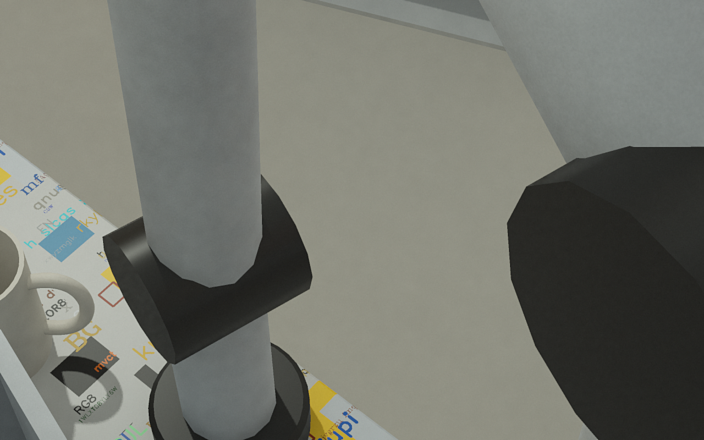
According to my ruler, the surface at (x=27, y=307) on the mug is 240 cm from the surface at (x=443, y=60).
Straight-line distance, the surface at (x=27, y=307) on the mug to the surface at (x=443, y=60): 240 cm.
